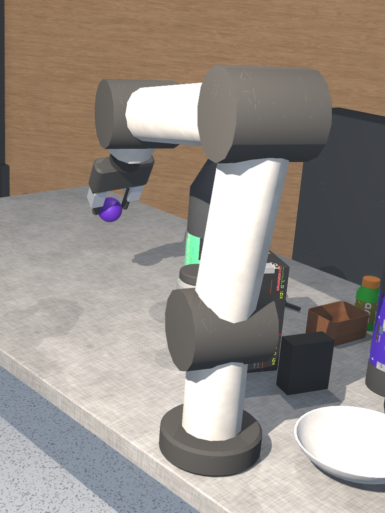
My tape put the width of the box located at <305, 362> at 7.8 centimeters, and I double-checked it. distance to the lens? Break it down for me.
True size: about 7.8 cm (from the question)
Edges: (279, 360), (330, 366)
Size in the image = sqrt((330 - 279)^2 + (366 - 360)^2) = 51 px
Focal length: about 800 px
Depth = focal length * true size / size in the image = 800 * 7.8 / 51 = 122.4 cm
